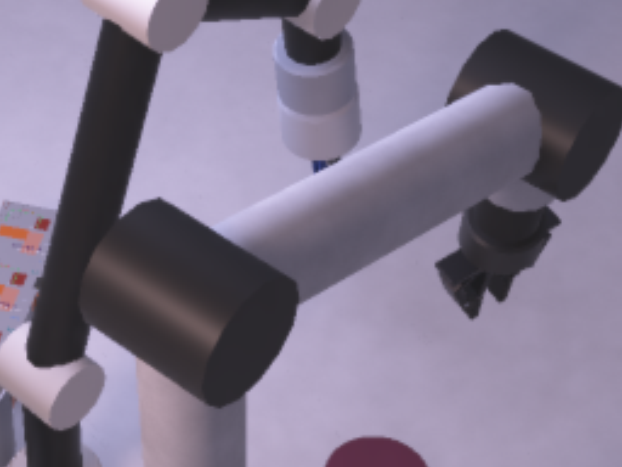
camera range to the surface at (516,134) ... 113.3 cm
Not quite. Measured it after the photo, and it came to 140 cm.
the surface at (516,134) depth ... 140 cm
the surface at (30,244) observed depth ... 214.2 cm
